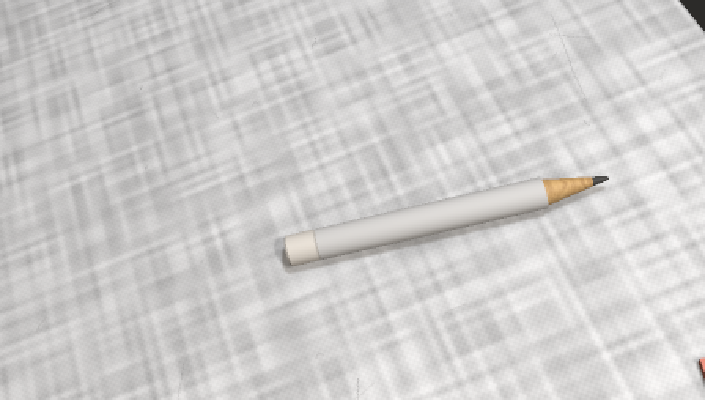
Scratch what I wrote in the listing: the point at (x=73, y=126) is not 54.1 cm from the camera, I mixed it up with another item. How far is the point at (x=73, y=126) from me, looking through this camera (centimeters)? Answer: 45.5 cm.
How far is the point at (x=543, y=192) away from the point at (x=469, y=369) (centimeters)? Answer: 8.2 cm.
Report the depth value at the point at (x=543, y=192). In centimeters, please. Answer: 38 cm.
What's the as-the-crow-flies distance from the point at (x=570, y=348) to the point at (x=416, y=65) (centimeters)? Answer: 16.1 cm.
